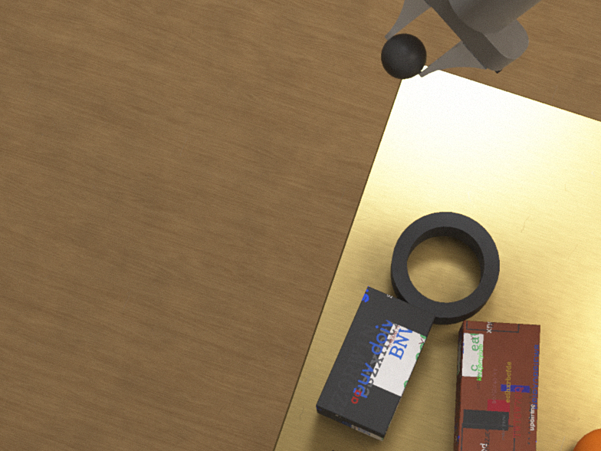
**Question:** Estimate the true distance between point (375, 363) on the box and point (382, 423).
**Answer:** Roughly 6 centimetres.

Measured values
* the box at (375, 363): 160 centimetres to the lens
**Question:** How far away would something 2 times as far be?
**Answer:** 320 centimetres.

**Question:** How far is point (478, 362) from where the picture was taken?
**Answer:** Roughly 160 centimetres.

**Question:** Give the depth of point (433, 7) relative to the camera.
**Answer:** Roughly 137 centimetres.

